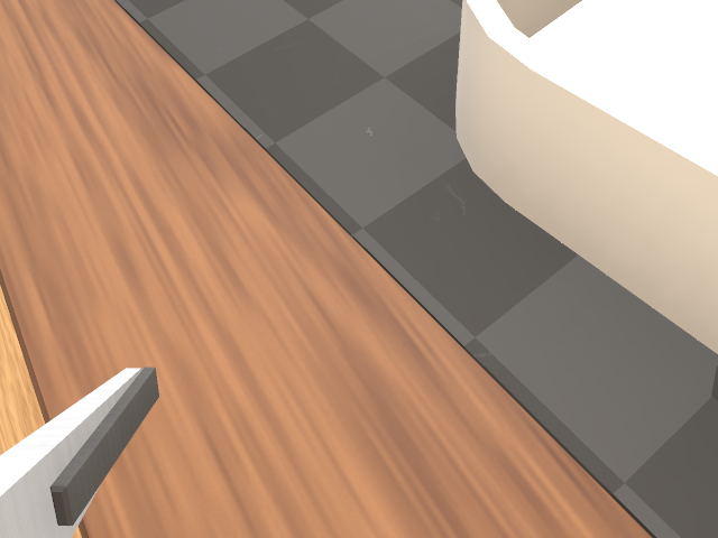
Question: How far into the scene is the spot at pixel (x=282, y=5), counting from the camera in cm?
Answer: 21.2 centimeters

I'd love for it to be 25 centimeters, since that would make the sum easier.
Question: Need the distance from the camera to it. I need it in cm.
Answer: 21.2 centimeters

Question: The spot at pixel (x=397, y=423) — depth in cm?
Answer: 12.9 centimeters

